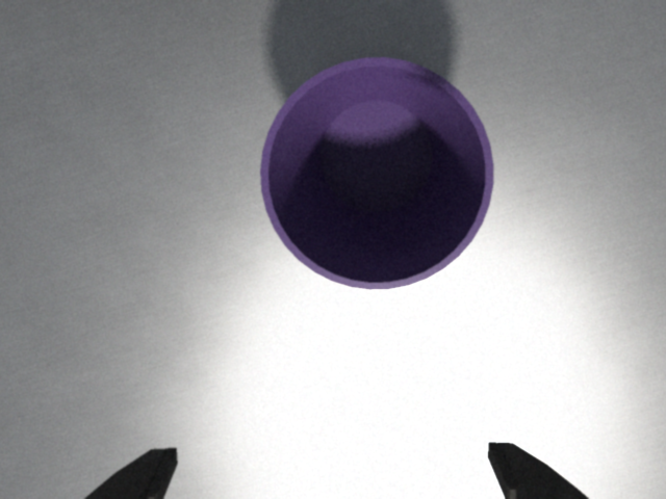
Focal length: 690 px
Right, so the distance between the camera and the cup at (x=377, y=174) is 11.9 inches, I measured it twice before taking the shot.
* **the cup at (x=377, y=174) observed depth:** 11.9 inches.
